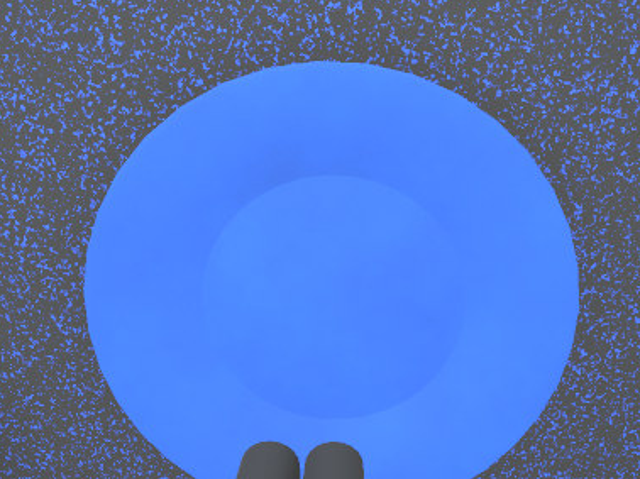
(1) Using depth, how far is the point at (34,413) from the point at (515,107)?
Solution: 26.2 centimetres
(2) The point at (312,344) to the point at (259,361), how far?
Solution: 2.6 centimetres
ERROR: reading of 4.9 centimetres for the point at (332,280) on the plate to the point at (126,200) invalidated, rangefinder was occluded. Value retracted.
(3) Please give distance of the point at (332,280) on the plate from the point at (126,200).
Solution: 9 centimetres
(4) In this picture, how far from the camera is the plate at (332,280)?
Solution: 23.8 centimetres
